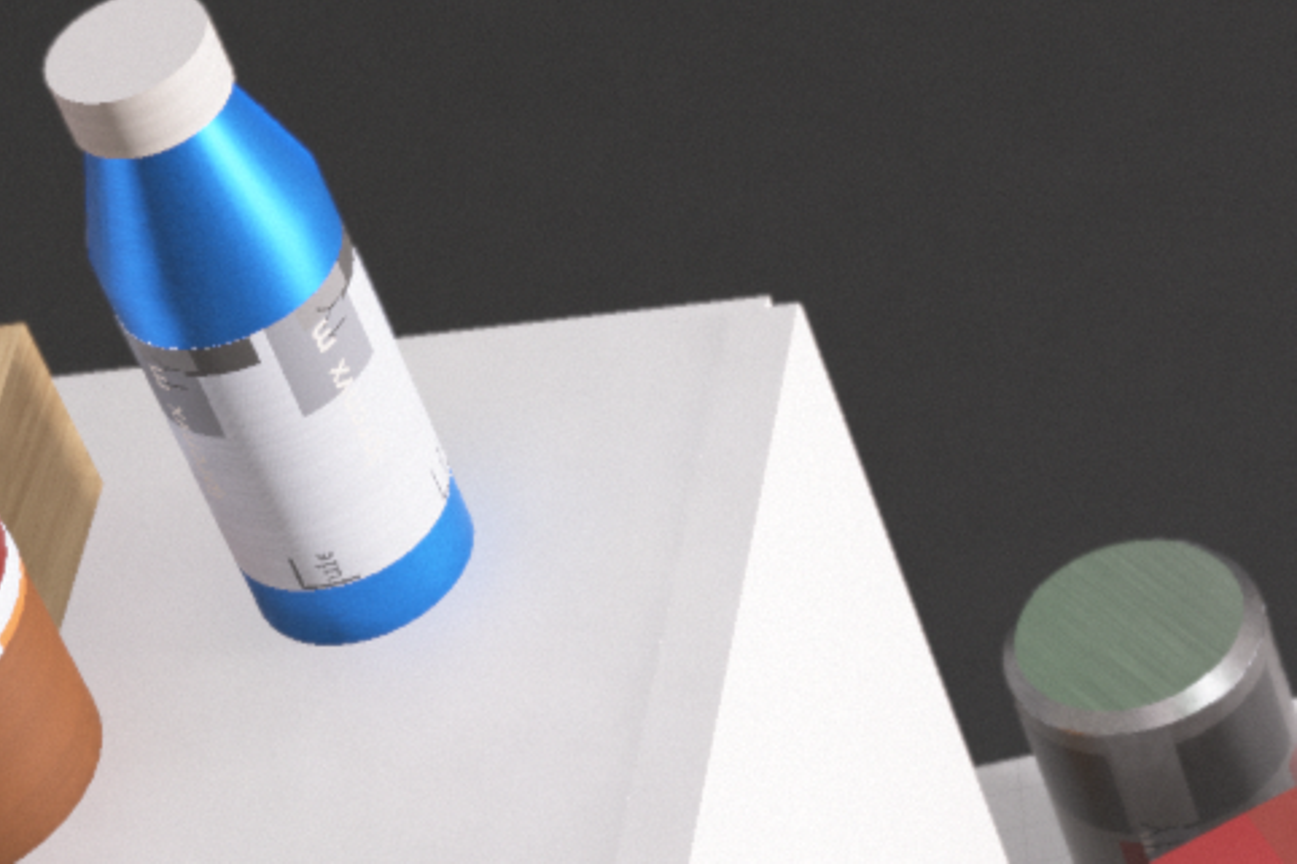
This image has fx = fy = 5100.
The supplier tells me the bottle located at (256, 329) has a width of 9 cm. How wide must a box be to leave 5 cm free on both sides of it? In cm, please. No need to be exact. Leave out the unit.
19
